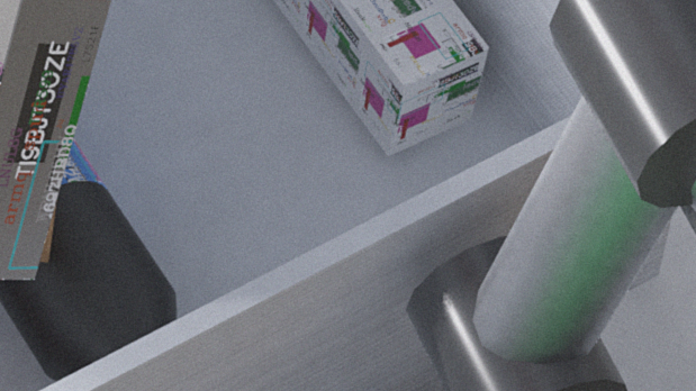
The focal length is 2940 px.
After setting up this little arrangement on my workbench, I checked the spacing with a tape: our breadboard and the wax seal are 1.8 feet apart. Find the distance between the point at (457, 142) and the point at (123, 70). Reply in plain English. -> Just about 0.7 feet.
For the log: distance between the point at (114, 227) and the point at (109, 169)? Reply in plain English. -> 0.4 feet or so.
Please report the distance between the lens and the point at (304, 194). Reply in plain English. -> Somewhere near 5.9 feet.
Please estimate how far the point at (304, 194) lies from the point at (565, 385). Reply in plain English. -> Somewhere around 1.2 feet.
